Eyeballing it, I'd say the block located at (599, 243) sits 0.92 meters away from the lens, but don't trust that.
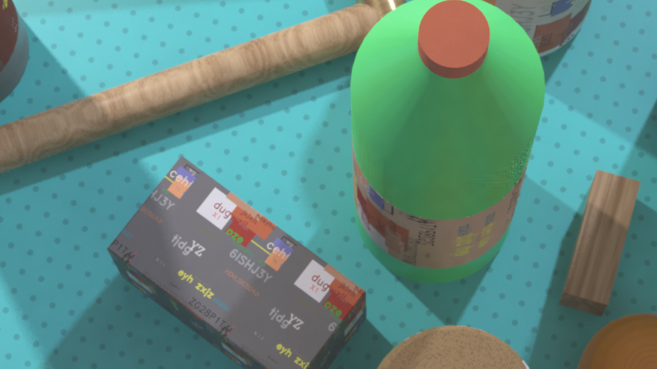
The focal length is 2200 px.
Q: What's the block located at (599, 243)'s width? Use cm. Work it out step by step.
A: Distance from the camera ≈ 117.6 cm
Edge pixels: (576, 237), (622, 249)
Size in the image = sqrt((622 - 576)^2 + (249 - 237)^2) = 48 px
Actual size = distance from the camera * size in the image / focal length = 117.6 * 48 / 2200 = 2.6 cm
